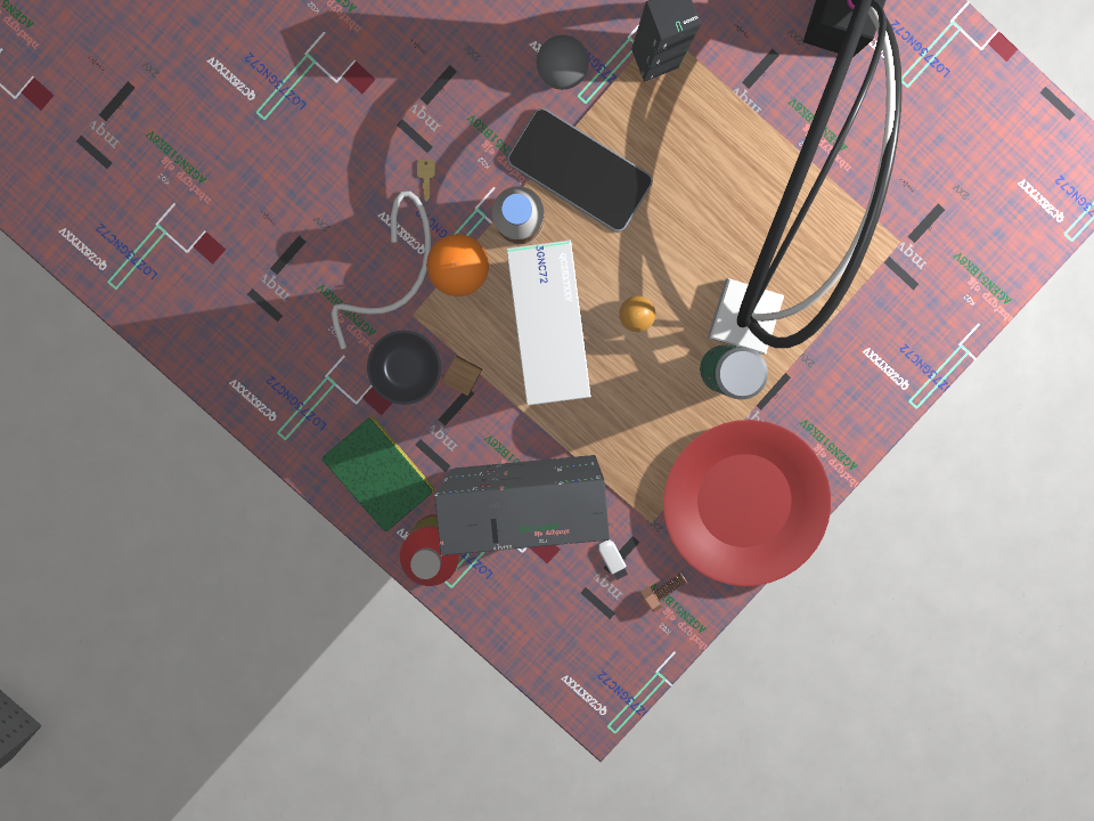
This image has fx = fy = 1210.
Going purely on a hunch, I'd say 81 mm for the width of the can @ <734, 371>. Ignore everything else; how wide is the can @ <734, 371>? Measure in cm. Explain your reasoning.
Depth ≈ 121.9 cm
Endpoints: (725, 395), (741, 346)
Span in the image = √((741 - 725)² + (395 - 346)²) = 52 px
Real span = depth × span in the image / focal length = 121.9 × 52 / 1210 = 5.2 cm
